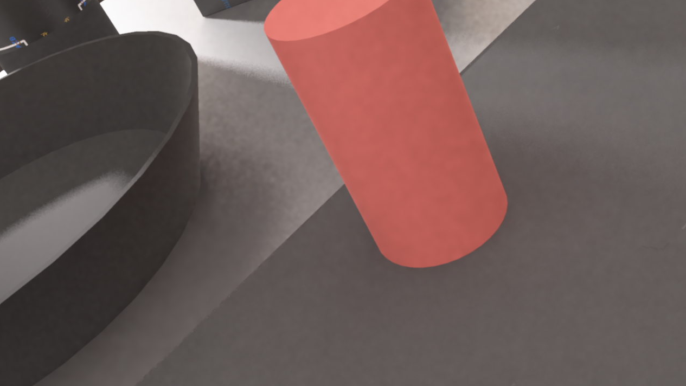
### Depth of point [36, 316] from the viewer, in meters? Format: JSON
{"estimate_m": 0.255}

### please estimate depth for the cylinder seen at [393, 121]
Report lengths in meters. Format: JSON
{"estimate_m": 0.211}

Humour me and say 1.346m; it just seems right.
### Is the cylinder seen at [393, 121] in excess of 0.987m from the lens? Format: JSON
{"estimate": false}

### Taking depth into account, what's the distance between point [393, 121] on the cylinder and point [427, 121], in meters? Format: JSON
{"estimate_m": 0.01}

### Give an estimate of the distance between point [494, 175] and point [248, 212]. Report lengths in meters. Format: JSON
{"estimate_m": 0.108}

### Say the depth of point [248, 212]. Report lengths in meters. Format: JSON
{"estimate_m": 0.309}

